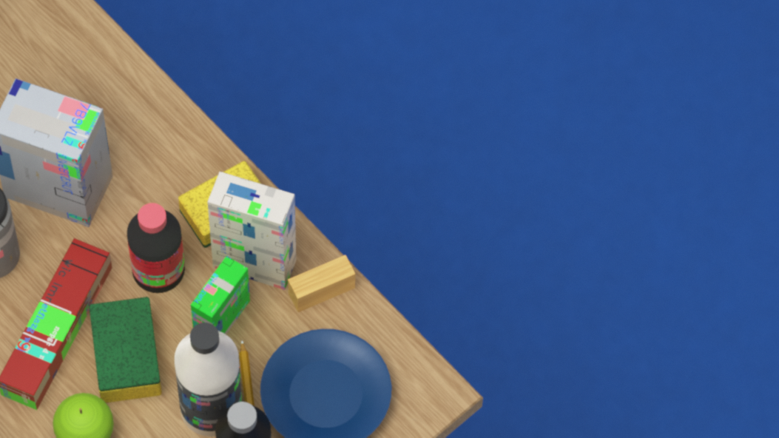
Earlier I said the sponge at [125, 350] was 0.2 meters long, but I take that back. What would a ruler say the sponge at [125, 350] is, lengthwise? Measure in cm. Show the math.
Depth ≈ 321.3 cm
Edges: (118, 301), (131, 399)
Apparent size = √((131 - 118)² + (399 - 301)²) = 99 px
Focal length ≈ 2960 px
Actual size = depth × apparent size / focal length = 321.3 × 99 / 2960 = 10.7 cm
